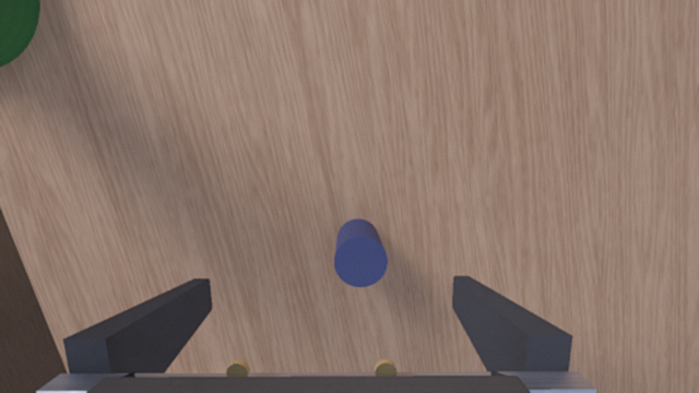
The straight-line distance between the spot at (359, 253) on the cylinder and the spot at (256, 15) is 15 centimeters.
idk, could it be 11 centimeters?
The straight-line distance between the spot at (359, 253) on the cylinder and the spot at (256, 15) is 15 centimeters.
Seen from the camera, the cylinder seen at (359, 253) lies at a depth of 13.5 centimeters.
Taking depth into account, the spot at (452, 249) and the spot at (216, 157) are 16.7 centimeters apart.
